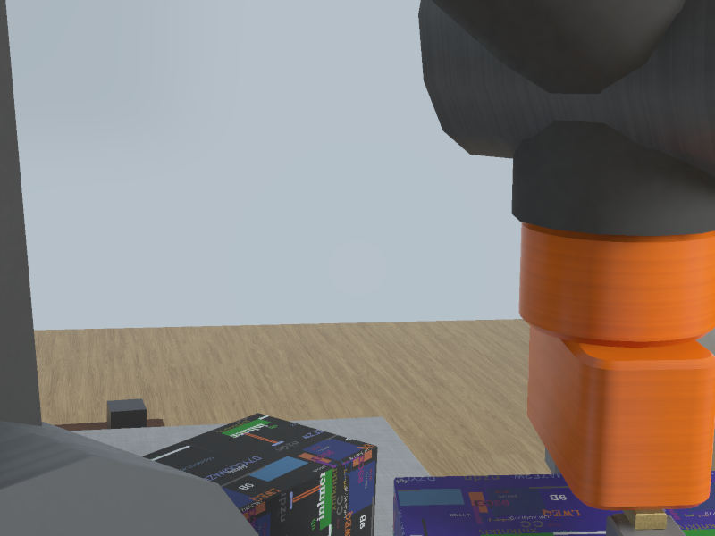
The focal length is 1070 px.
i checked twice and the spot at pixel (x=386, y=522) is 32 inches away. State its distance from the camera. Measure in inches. 32 inches
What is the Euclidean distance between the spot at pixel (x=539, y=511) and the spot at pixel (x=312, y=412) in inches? approximately 163 inches
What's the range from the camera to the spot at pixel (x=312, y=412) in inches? approximately 181.1 inches
